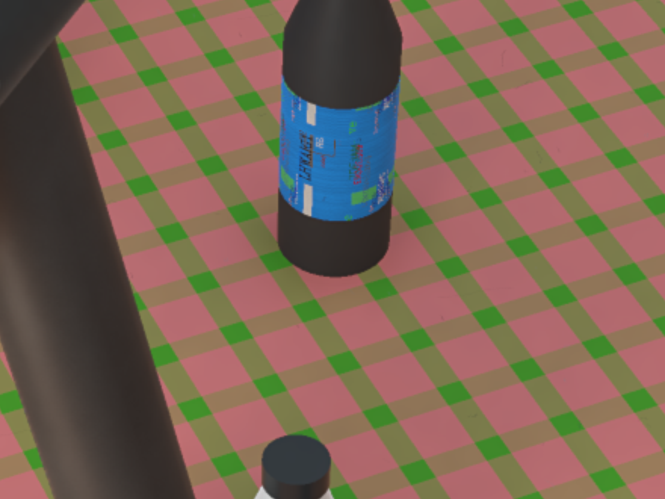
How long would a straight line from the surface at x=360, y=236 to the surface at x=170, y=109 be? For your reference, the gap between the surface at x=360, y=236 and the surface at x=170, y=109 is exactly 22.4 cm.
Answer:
22.4 cm
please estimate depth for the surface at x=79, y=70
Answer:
231.4 cm
